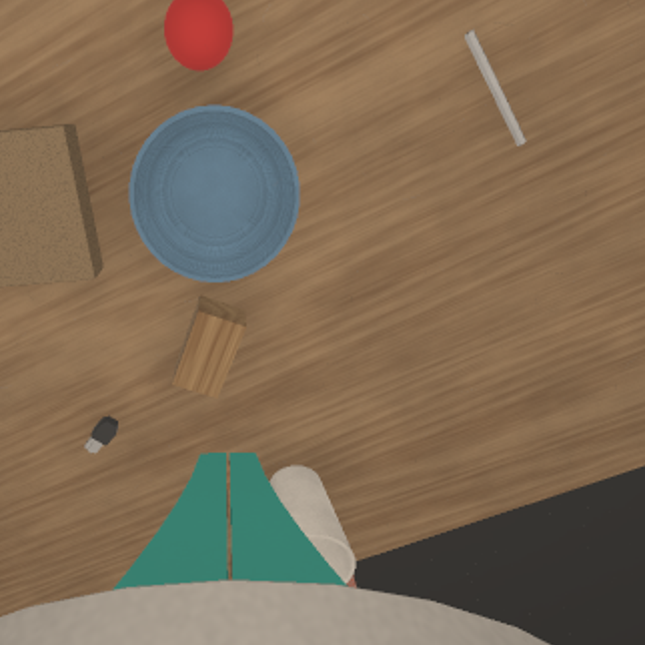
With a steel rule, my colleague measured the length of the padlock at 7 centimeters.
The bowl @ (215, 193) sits 35 centimeters from the camera.
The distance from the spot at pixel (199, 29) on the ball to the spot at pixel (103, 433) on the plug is 30 centimeters.
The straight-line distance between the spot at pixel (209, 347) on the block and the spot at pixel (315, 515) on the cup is 16 centimeters.
